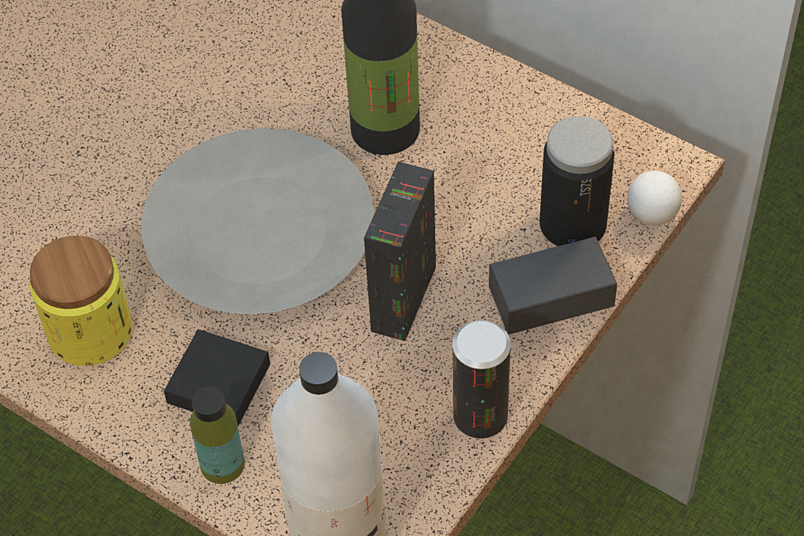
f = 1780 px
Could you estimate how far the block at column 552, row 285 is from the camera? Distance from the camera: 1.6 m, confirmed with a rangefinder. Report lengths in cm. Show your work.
Depth ≈ 160.0 cm (given)
Answer: 160.0 cm
